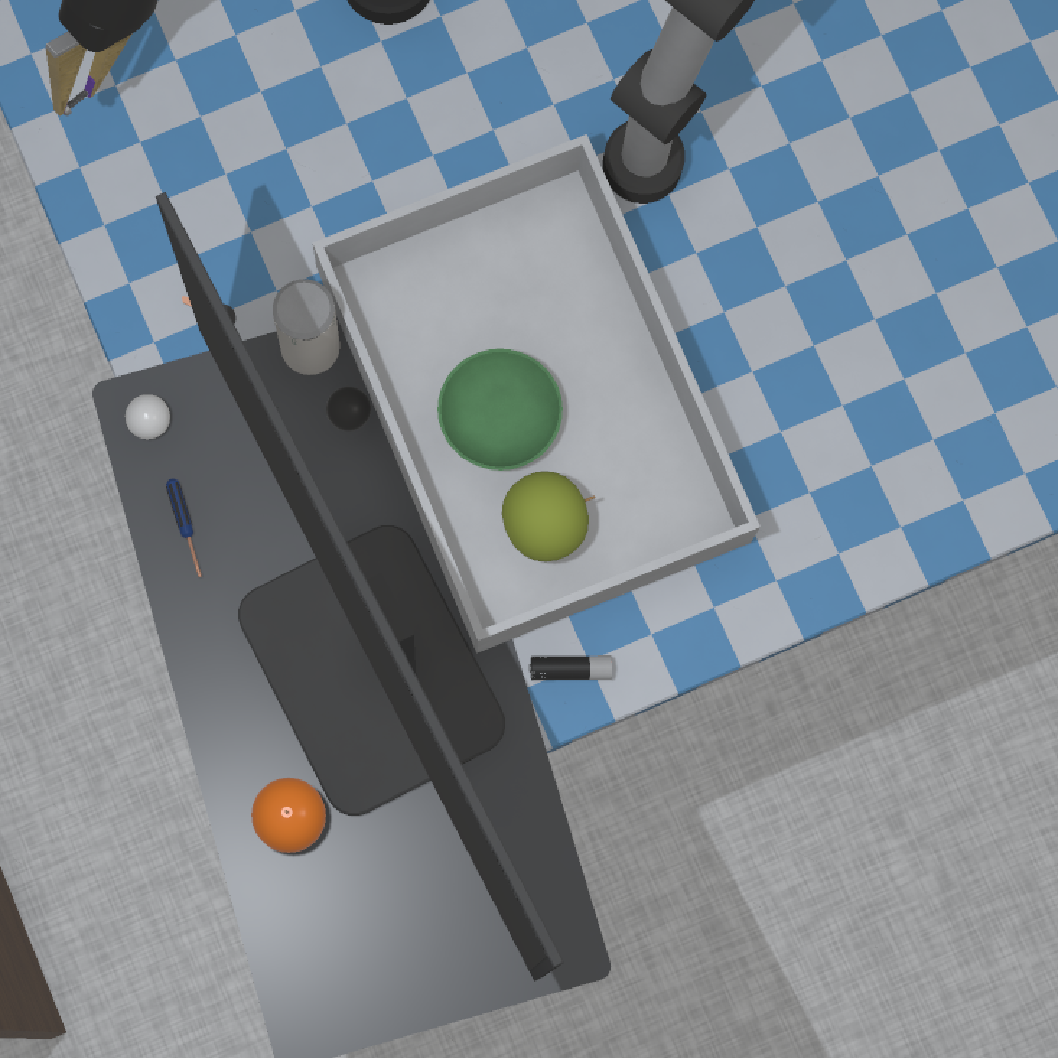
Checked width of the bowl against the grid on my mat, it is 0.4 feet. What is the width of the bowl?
0.4 feet wide.
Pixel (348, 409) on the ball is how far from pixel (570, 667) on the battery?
It comes to 1.1 feet.
